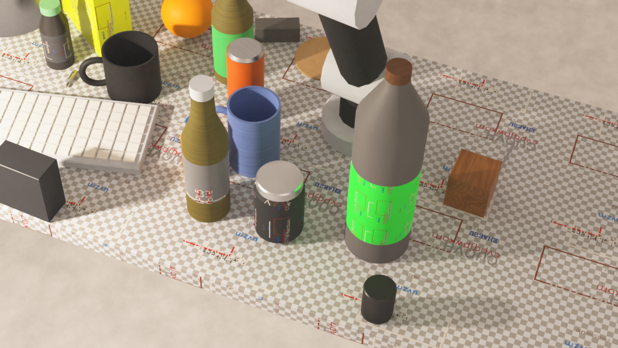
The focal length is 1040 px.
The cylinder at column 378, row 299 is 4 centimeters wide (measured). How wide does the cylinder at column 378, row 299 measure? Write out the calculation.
Actual size = 4.0 cm (your figure)
There's nothing to calculate: the width is 4.0 cm.
